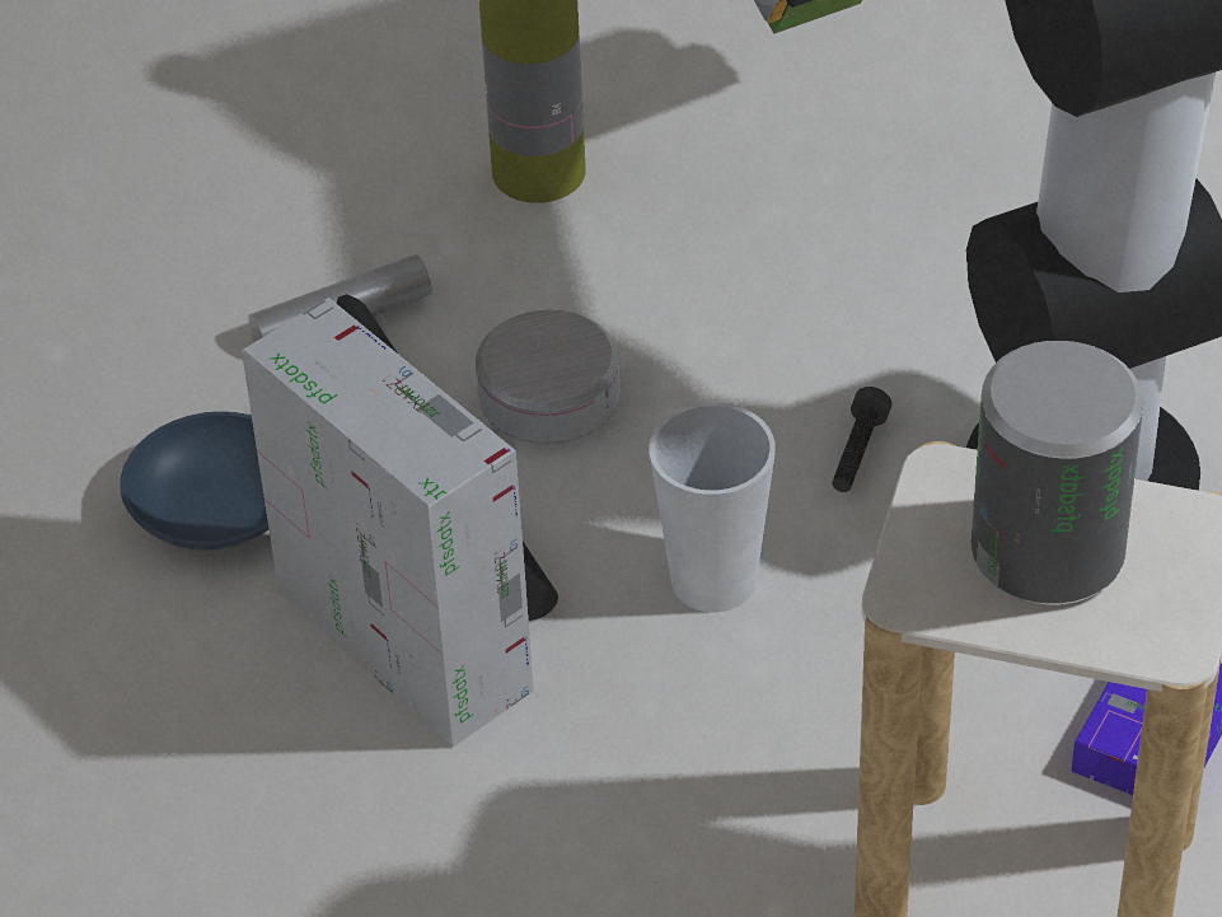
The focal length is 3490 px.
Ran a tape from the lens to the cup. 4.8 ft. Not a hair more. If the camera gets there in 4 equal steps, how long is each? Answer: That would be 1.2 ft.
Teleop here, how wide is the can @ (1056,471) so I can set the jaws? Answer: 0.2 ft
